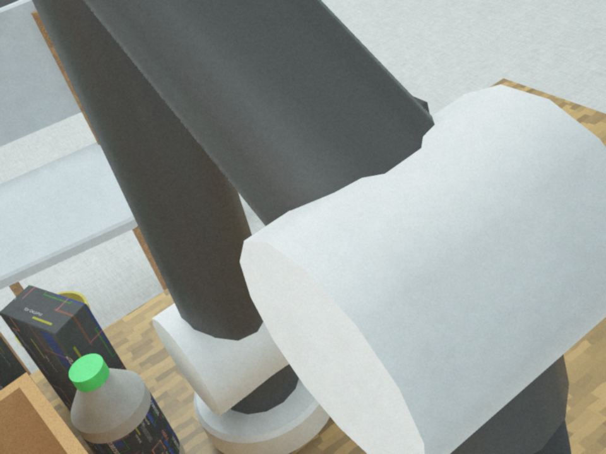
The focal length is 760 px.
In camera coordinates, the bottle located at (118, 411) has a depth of 63 cm.
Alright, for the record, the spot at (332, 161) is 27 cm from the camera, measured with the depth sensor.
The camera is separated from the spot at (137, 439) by 66 cm.
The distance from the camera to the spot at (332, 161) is 27 cm.
